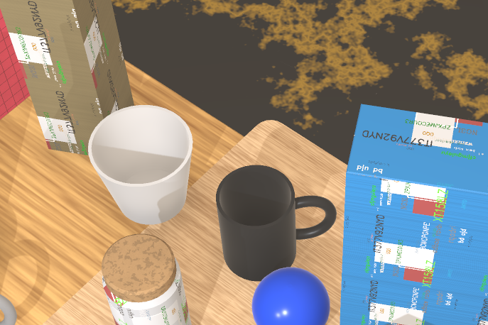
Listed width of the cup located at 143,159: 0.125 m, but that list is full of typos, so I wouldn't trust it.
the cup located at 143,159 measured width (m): 0.09
